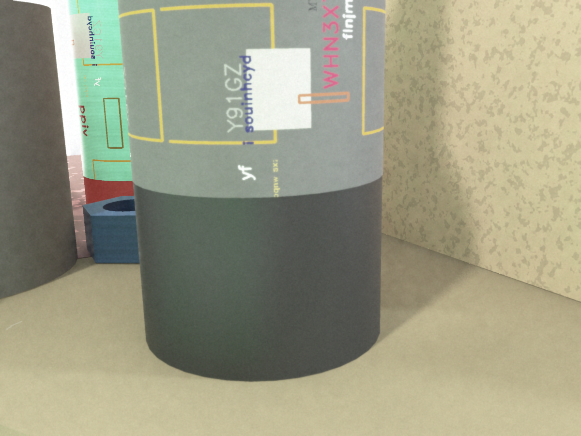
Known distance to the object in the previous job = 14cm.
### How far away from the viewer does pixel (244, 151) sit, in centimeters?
12cm

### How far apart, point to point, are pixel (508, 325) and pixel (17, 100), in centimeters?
14.9cm

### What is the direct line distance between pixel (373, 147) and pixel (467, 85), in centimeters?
7.6cm

